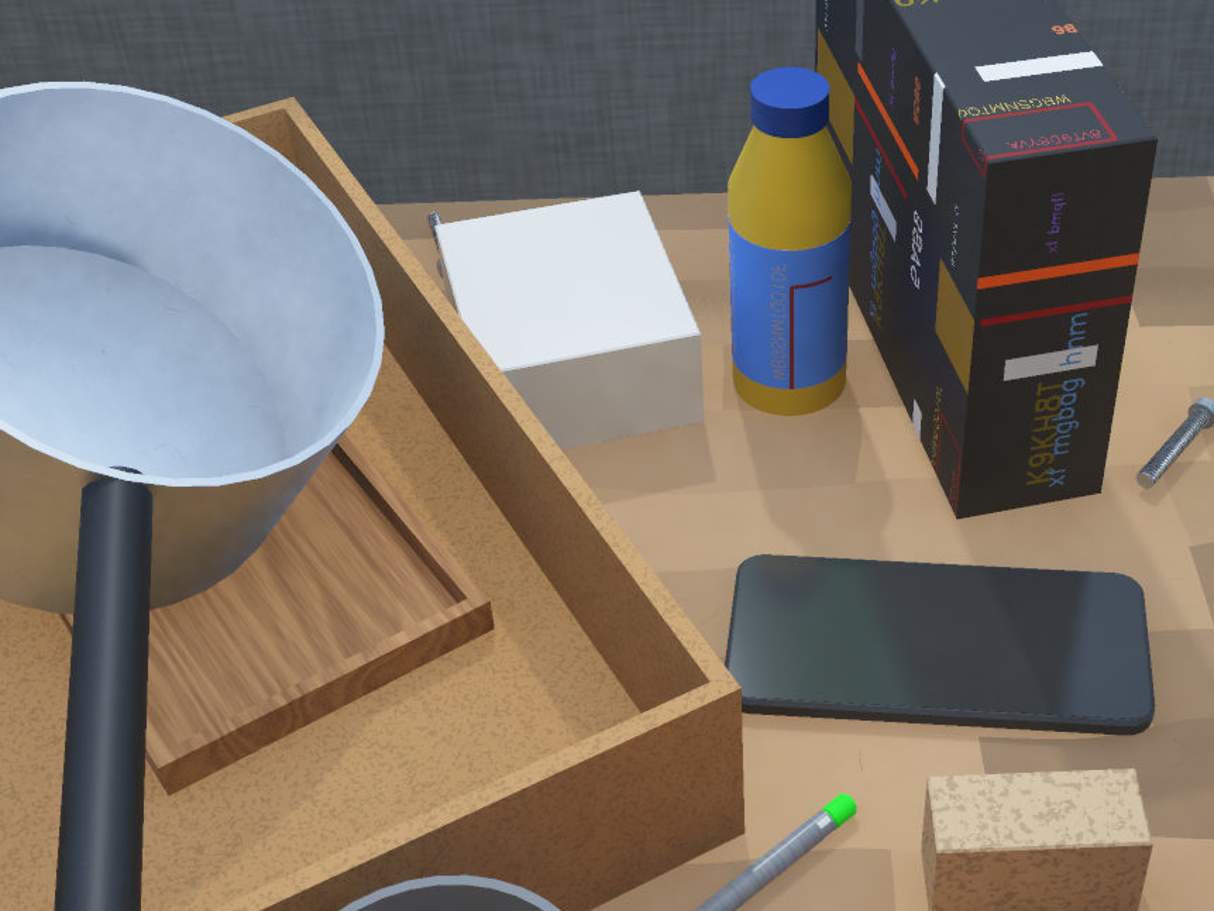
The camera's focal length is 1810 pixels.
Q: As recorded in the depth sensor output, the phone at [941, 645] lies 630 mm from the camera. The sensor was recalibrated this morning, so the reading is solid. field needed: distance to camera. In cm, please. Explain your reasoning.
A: Depth = 63.0 cm (as stated)
There's nothing to calculate: the depth is 63.0 cm.
